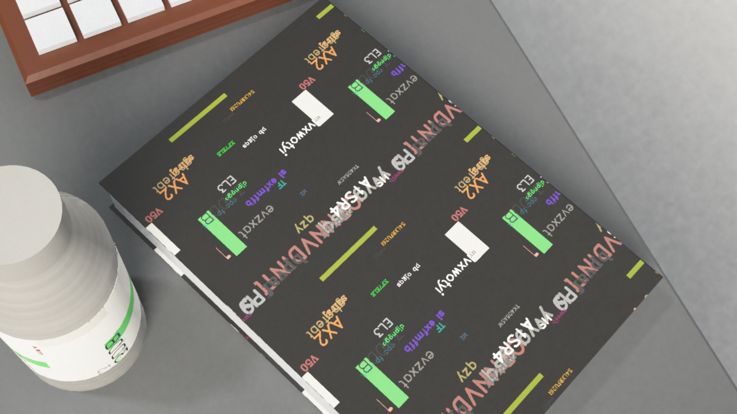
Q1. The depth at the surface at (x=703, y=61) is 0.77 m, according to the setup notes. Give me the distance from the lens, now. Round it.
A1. 0.77 m

